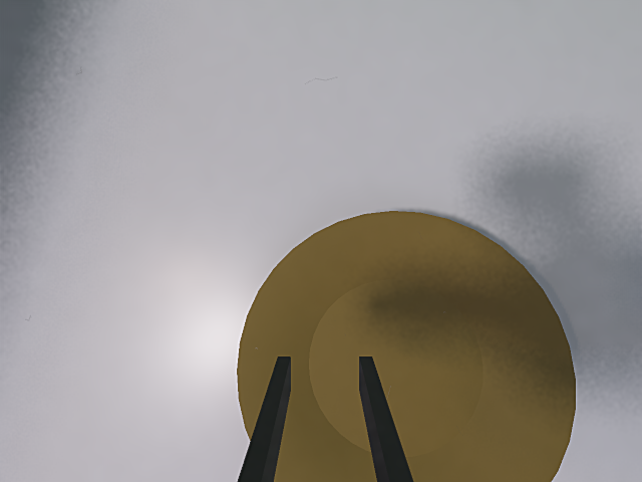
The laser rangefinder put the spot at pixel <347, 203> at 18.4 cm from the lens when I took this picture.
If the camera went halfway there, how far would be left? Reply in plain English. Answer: It works out to 9.2 cm.
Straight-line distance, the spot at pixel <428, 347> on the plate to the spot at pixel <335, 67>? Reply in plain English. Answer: From the spot at pixel <428, 347> on the plate to the spot at pixel <335, 67> it is 17.3 cm.
